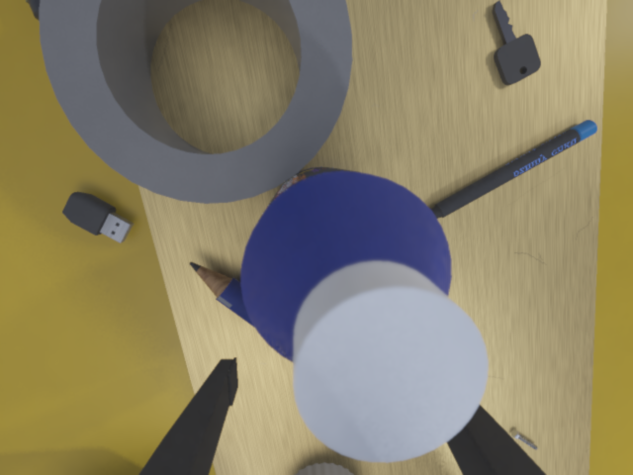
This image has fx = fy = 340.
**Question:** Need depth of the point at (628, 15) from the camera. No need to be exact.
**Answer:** Around 7 inches.

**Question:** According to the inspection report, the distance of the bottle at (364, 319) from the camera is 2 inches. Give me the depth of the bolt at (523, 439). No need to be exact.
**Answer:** Around 9 inches.

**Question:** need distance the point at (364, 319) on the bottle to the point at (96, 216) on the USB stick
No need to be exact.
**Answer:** Around 7 inches.

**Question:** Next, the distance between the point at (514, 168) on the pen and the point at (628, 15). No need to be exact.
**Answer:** Around 4 inches.

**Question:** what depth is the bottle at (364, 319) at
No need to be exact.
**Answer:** 2 inches.

